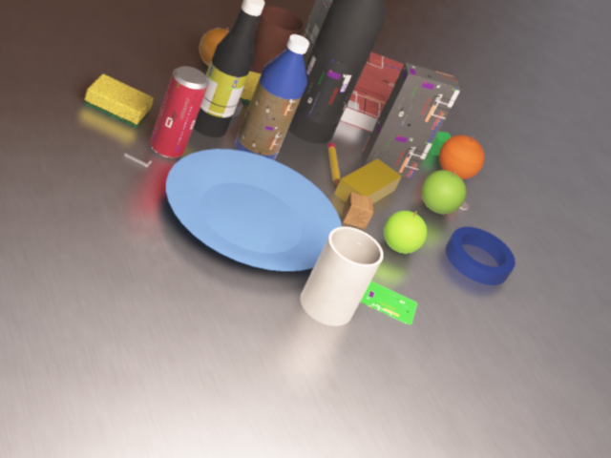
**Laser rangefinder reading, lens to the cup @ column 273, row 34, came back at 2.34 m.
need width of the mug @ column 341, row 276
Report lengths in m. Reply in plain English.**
0.09 m

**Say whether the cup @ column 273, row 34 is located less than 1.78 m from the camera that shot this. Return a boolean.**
False

